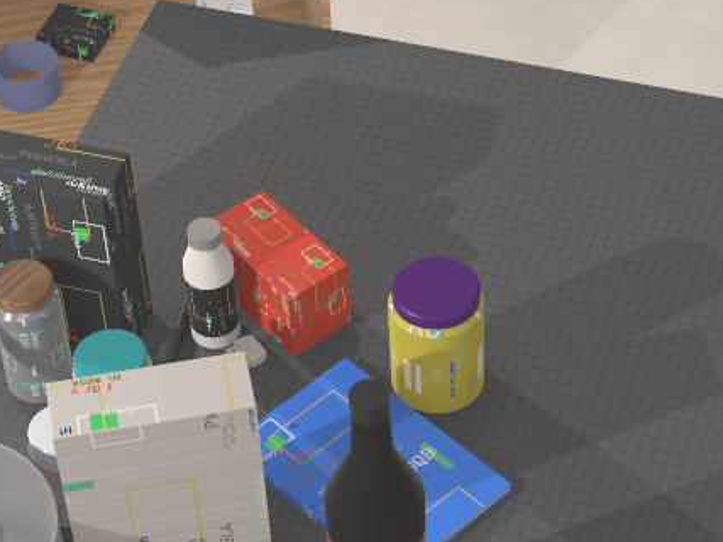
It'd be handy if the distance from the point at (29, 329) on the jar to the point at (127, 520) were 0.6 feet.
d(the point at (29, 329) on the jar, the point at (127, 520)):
0.8 feet
